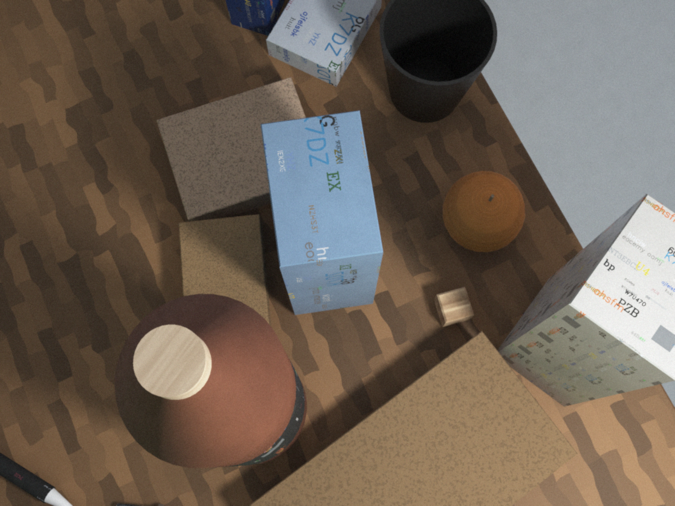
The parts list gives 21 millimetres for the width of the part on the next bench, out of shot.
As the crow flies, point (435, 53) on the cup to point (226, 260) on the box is 254 millimetres.
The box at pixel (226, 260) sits 639 millimetres from the camera.
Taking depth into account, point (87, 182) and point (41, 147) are 52 millimetres apart.
